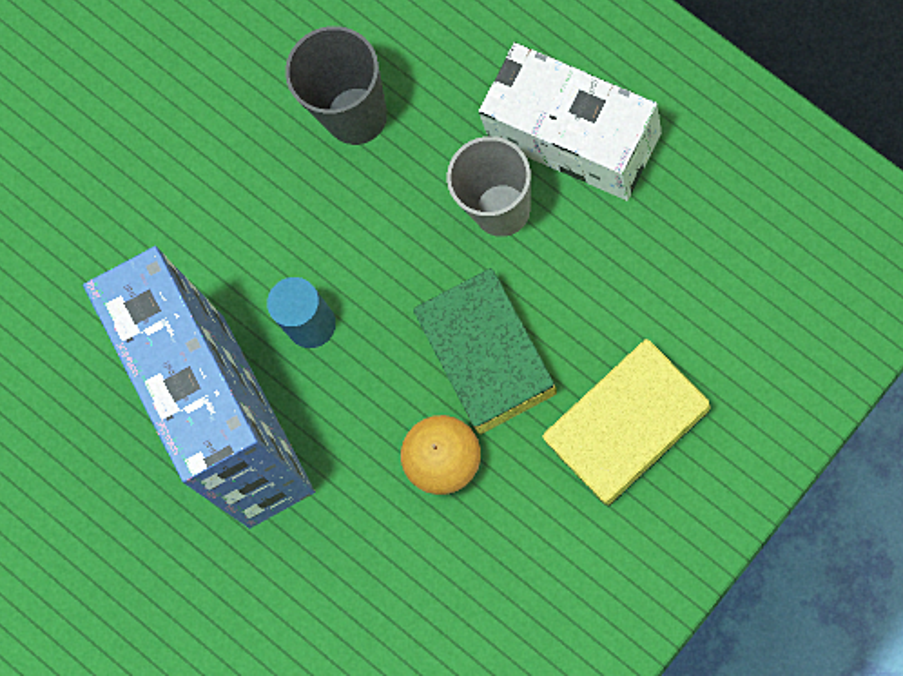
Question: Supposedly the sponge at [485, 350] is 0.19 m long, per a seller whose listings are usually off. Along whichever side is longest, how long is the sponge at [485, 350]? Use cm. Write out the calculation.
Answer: Distance ≈ 181.0 cm
Edge pixels: (452, 289), (517, 412)
Apparent size = √((517 − 452)² + (412 − 289)²) = 139 px
Focal length ≈ 2280 px
Physical size = distance × apparent size / focal length = 181.0 × 139 / 2280 = 11.0 cm
